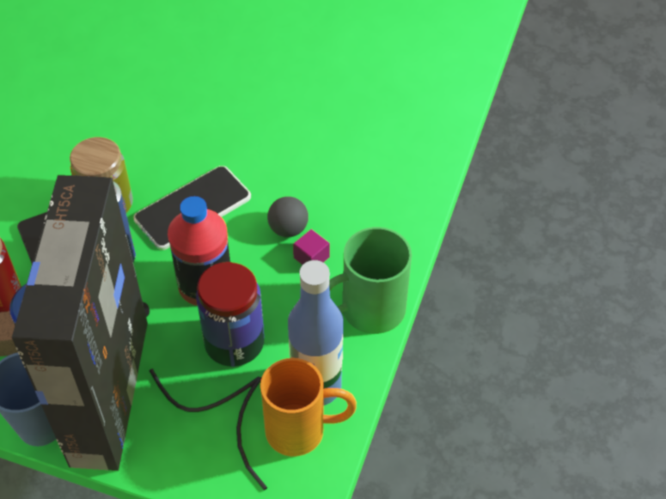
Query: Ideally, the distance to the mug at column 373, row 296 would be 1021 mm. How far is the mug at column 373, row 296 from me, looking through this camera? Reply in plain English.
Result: The distance between the lens and the mug at column 373, row 296 is 1270 mm.
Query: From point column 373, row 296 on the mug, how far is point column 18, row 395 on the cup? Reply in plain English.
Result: A straight line from point column 373, row 296 on the mug to point column 18, row 395 on the cup would be 423 mm long.
